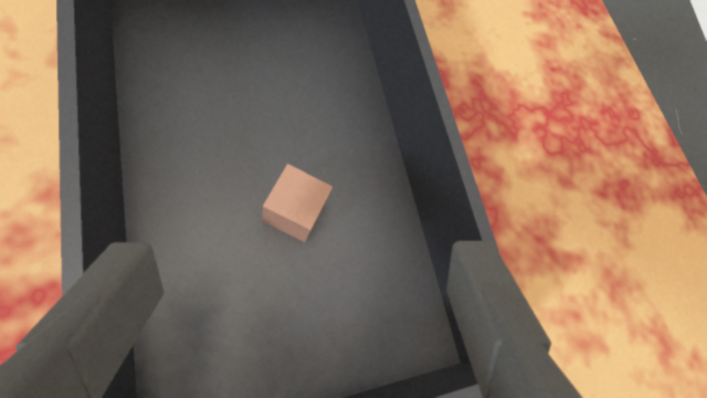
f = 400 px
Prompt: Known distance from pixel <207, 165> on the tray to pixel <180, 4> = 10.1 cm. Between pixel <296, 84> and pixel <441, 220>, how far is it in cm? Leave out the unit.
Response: 11.2

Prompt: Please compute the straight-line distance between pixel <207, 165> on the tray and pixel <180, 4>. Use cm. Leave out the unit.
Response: 10.1

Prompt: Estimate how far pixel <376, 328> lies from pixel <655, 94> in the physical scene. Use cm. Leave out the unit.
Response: 27.8

